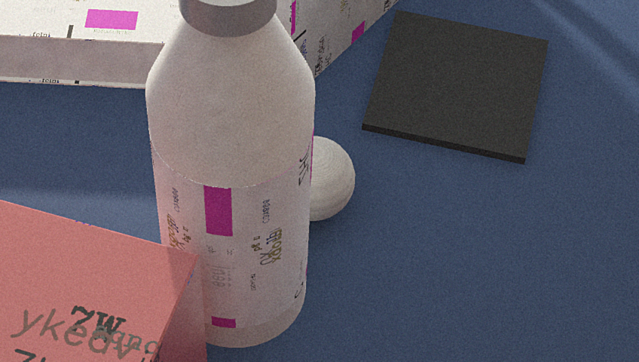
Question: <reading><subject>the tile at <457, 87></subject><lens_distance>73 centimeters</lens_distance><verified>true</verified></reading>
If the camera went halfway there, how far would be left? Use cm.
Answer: 36.5

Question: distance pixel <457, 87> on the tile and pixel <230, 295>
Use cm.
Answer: 21.2

